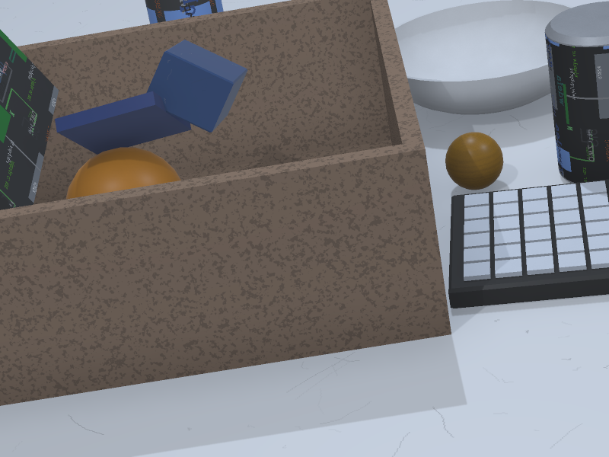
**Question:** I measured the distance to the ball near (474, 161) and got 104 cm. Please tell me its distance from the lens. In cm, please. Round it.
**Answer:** 104

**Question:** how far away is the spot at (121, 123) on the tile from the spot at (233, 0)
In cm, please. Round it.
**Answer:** 58

